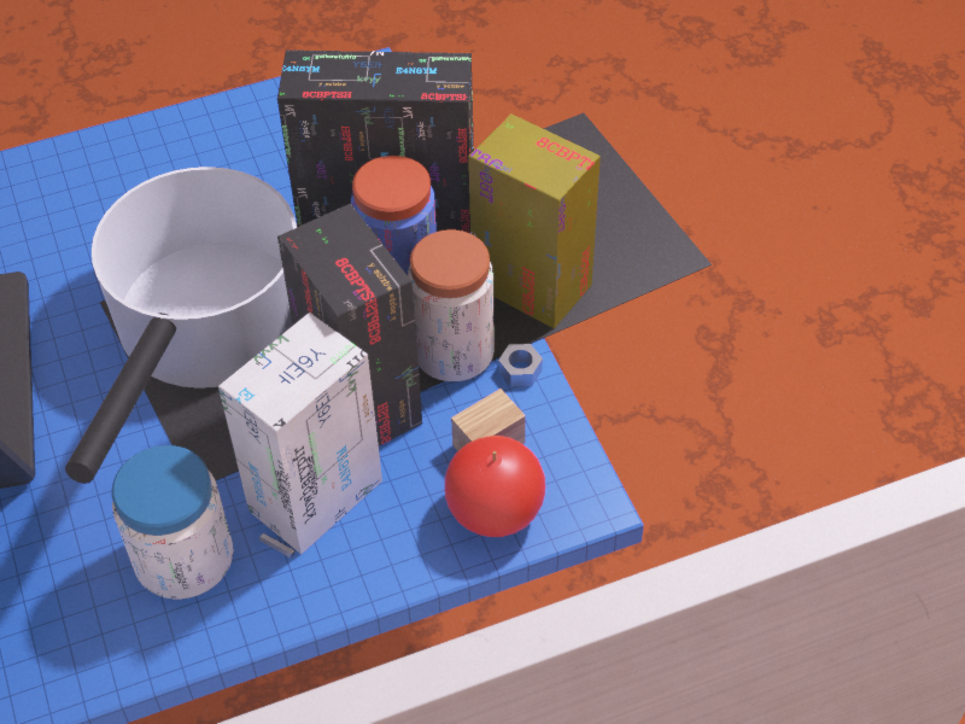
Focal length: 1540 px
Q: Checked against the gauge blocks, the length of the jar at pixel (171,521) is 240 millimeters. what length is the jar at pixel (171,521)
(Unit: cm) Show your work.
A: True size = 24.0 cm (as stated)
So the length is 24.0 cm.
